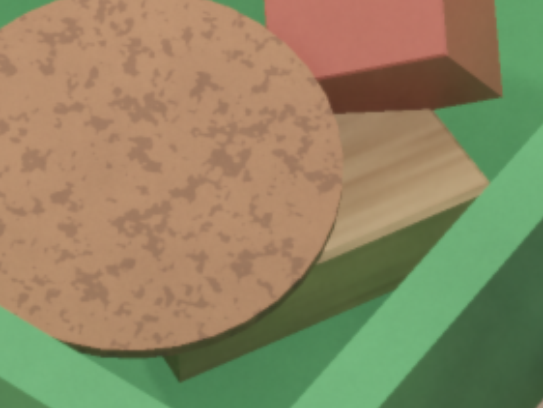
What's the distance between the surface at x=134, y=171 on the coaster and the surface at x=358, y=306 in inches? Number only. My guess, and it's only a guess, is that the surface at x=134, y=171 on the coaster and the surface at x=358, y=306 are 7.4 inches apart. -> 2.7
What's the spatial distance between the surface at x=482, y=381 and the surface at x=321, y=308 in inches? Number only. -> 2.4
